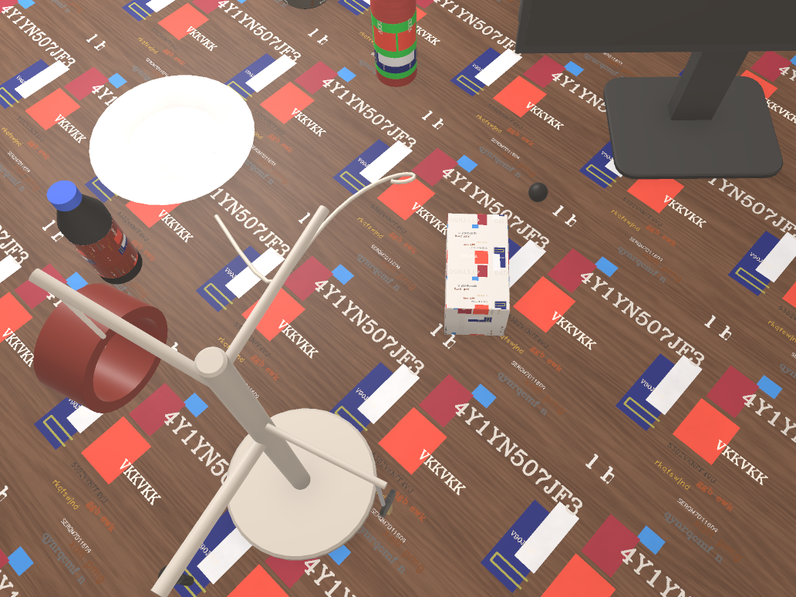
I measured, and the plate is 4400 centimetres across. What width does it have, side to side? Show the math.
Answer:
4400 centimetres can't be right, so I'll go by the picture.
Distance from the camera ≈ 90.9 cm
Edge pixels: (90, 161), (252, 118)
Apparent size = sqrt((252 - 90)^2 + (161 - 118)^2) = 168 px
Focal length ≈ 690 px
Actual size = distance from the camera * apparent size / focal length = 90.9 * 168 / 690 = 22.1 cm
